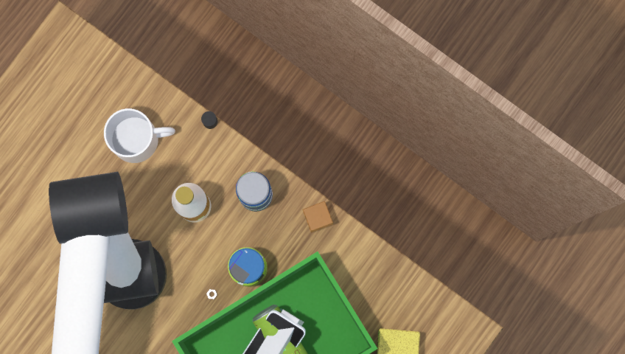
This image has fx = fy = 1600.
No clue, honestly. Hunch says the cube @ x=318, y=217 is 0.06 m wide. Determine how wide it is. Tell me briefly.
Somewhere near 0.04 m.
